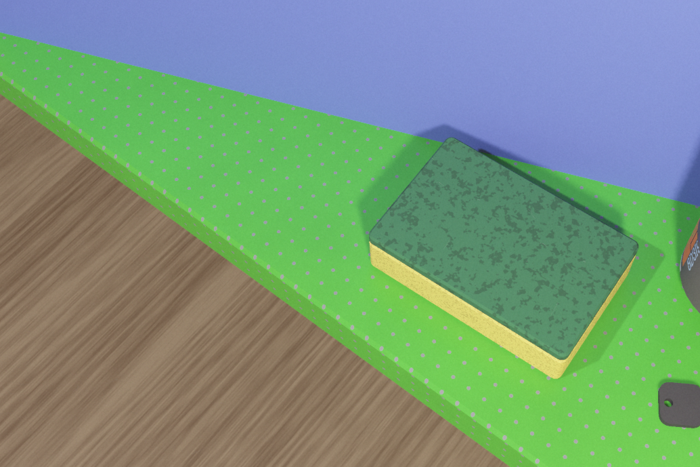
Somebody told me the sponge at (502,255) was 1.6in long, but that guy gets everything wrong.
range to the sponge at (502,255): 17.8in.
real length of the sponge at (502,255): 4.2in.
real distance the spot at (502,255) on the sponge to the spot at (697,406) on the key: 4.3in.
